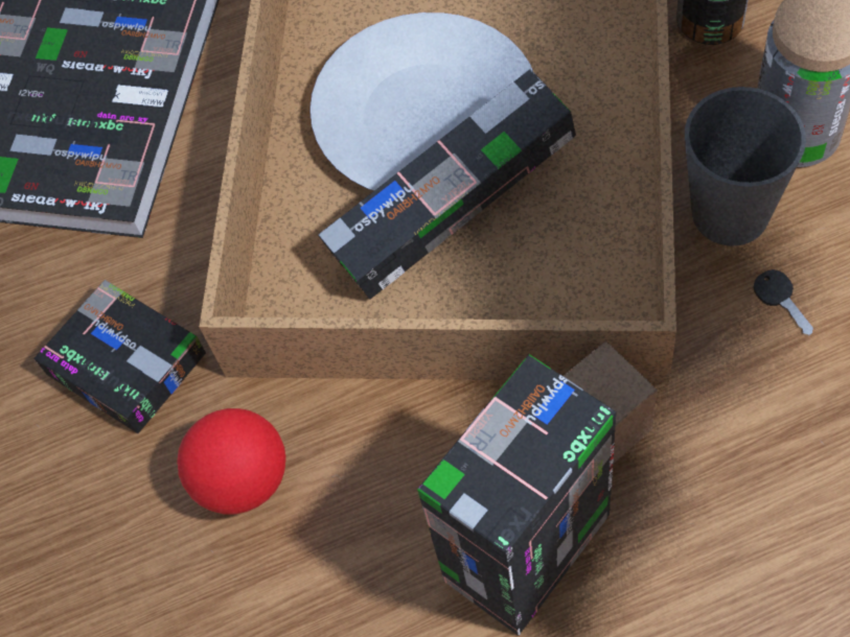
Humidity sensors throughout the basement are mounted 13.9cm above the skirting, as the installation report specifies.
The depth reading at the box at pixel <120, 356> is 89.9cm.
